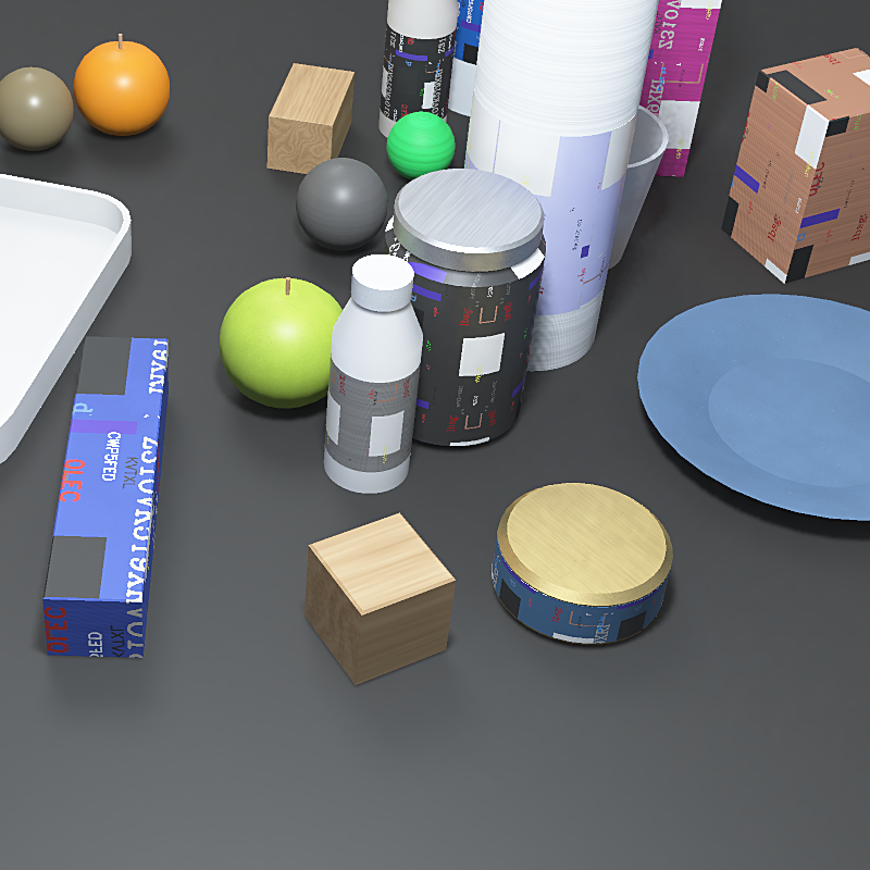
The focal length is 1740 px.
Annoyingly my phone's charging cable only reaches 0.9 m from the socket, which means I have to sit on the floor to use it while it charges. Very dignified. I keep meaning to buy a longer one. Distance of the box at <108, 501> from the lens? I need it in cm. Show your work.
True span ≈ 4.7 cm
Edges: (60, 492), (157, 501)
Span in pixels = √((157 - 60)² + (501 - 492)²) = 97 px
Depth = focal length × true span / span in pixels = 1740 × 4.7 / 97 = 84.3 cm
